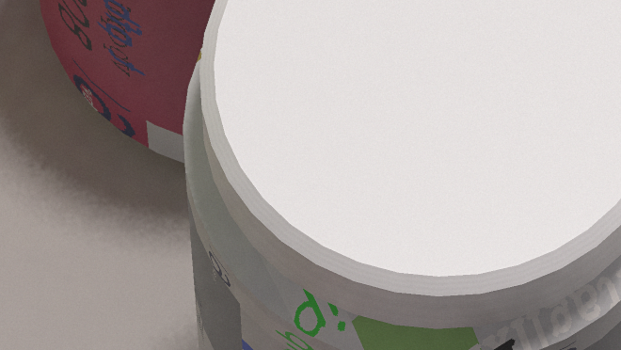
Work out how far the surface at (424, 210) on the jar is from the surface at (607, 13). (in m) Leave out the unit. 0.039
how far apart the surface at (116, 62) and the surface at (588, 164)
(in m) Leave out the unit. 0.136
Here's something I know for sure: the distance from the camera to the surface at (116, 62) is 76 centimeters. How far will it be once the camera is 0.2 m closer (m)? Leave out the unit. 0.56
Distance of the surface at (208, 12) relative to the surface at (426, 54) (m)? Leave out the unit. 0.085
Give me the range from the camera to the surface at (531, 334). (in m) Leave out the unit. 0.652
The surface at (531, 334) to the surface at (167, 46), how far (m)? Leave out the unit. 0.113
